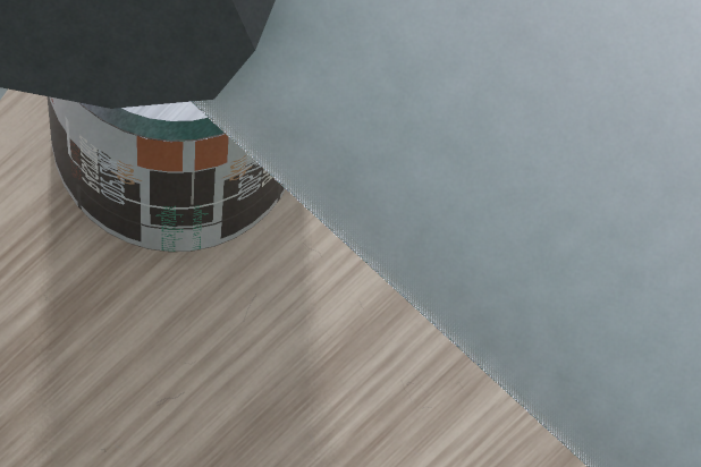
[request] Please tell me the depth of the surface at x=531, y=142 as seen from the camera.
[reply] approximately 38.5 cm
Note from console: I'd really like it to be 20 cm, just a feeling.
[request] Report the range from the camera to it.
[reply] approximately 38.5 cm
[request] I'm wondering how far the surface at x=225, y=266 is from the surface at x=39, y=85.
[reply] approximately 59.4 cm
